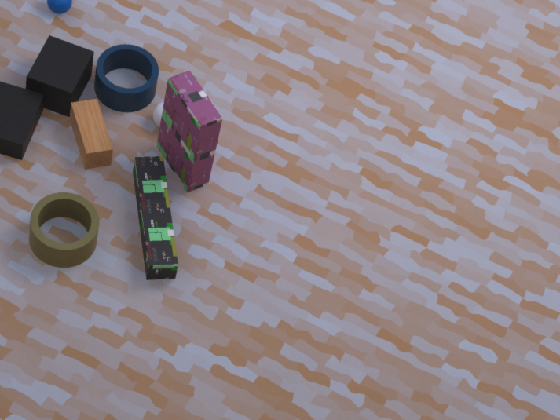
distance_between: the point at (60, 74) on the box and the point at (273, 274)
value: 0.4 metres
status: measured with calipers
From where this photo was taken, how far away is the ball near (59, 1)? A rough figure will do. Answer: about 2.5 metres
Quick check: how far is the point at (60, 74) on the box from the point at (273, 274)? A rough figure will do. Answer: 0.4 metres
